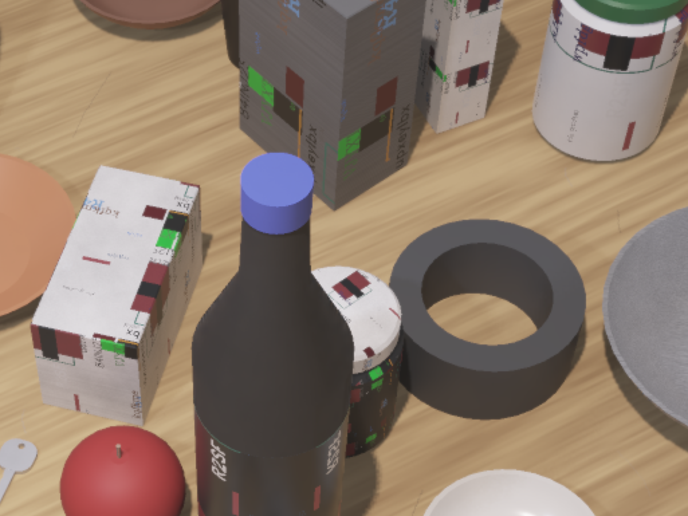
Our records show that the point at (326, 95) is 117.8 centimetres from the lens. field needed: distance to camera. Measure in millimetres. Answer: 1178
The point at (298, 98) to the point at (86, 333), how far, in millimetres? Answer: 255
